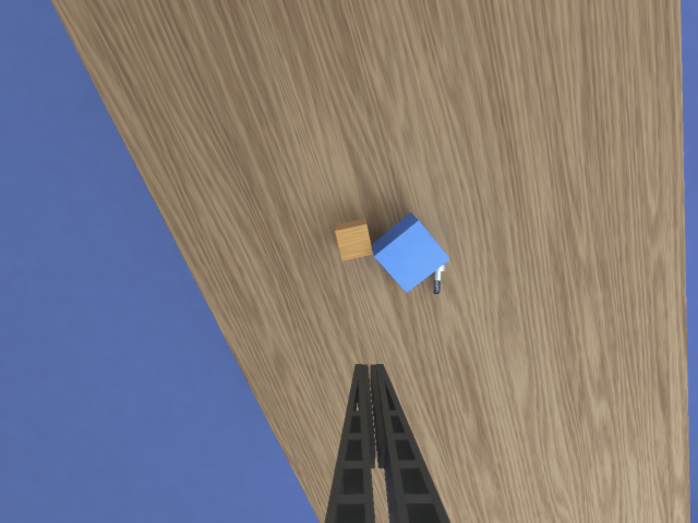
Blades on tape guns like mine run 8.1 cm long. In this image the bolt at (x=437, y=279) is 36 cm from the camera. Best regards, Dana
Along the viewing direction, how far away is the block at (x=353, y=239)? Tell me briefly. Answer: That's 32.5 cm.
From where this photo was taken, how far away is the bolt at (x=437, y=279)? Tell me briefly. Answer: Using the given value, 36 cm.
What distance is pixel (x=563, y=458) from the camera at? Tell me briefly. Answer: Depth: 45.3 cm.
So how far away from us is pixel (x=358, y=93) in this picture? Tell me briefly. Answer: The camera is 31.3 cm from pixel (x=358, y=93).
